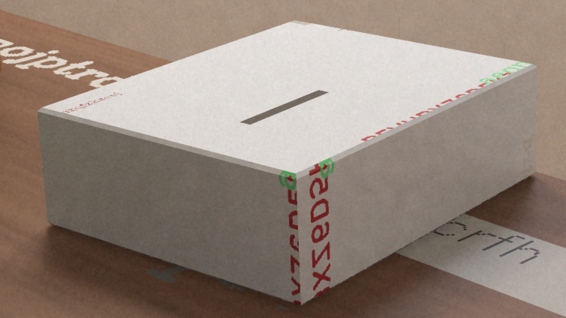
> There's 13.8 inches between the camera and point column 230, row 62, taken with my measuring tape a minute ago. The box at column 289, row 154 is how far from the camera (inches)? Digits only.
11.5
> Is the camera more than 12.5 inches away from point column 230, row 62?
yep
